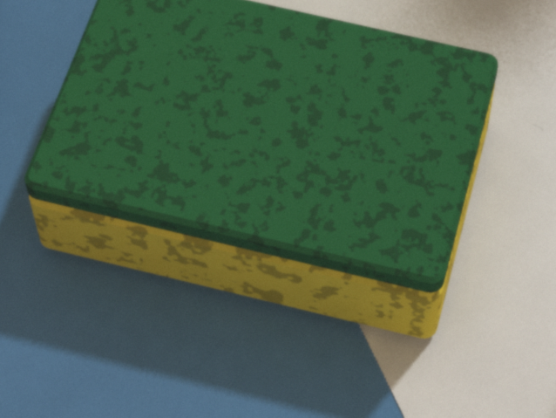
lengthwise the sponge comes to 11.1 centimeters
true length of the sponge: 11.1 centimeters
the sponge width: 7.8 centimeters
